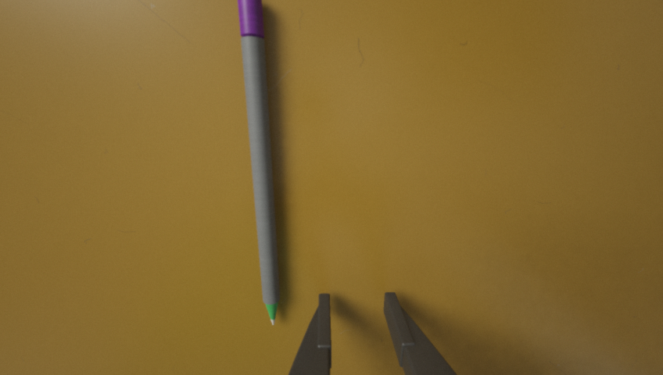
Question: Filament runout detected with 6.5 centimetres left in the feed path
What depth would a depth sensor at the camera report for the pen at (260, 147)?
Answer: roughly 10.6 centimetres

